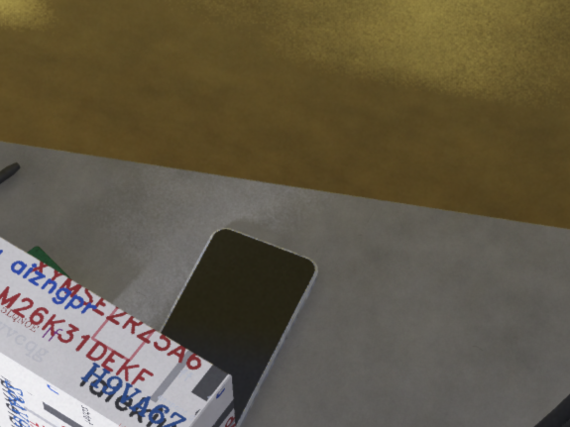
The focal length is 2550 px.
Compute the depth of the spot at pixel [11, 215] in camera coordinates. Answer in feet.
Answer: 5.6 ft.
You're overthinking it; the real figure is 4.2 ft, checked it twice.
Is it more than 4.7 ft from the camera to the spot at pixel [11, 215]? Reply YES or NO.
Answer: NO.
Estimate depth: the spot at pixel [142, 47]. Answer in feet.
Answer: 4.7 ft.
